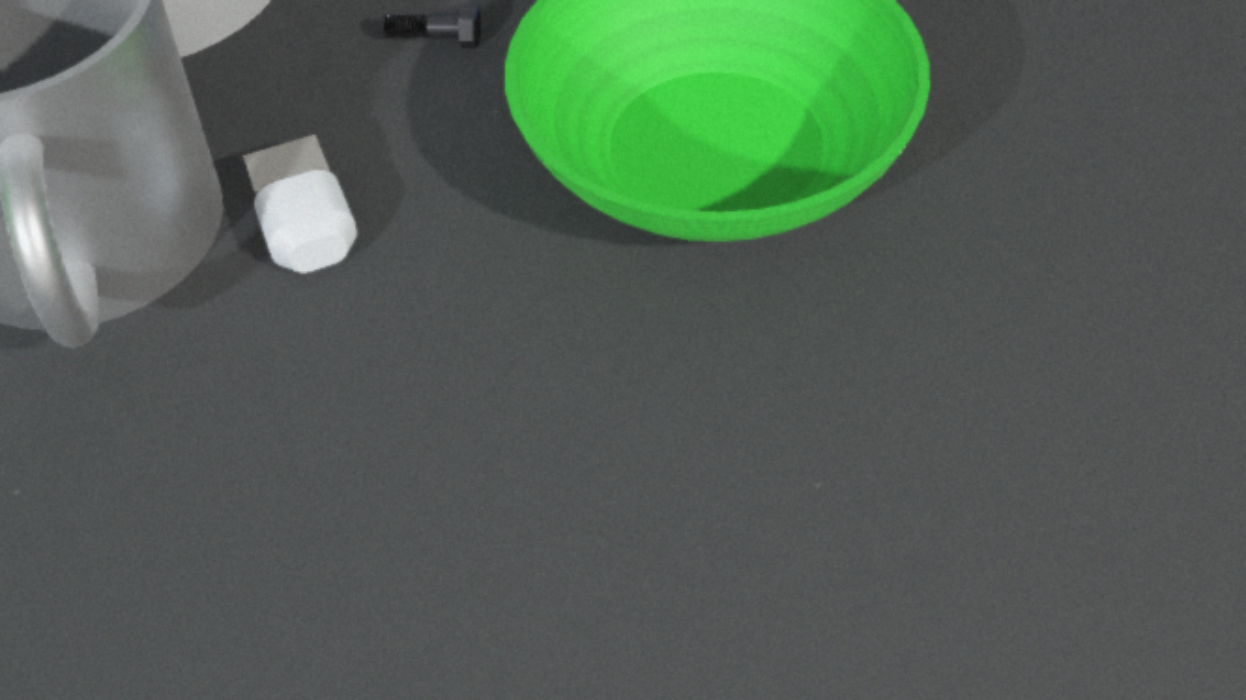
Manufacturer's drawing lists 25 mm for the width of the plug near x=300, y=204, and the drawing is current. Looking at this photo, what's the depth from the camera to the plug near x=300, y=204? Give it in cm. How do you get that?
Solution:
True size = 2.5 cm (given)
Edge pixels: (259, 219), (340, 192)
Size in the image = √((340 − 259)² + (219 − 192)²) = 85 px
Focal length ≈ 1590 px
Depth = focal length × true size ÷ size in the image = 1590 × 2.5 ÷ 85 = 46.8 cm
